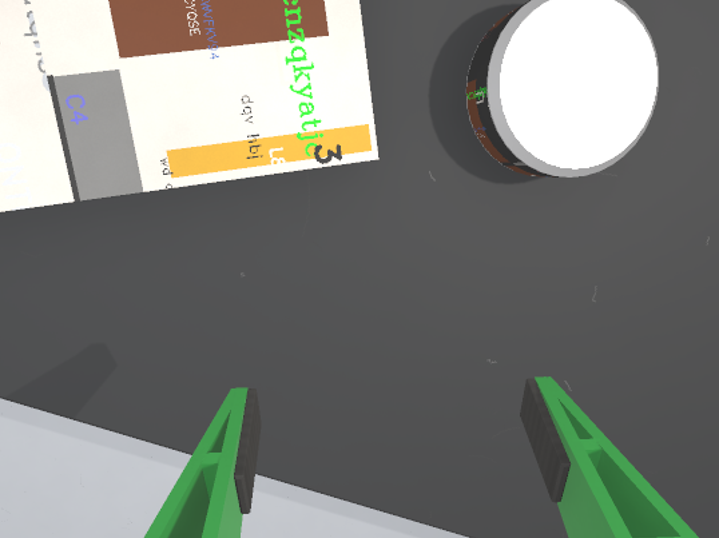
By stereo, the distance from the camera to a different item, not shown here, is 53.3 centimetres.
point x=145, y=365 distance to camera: 29 centimetres
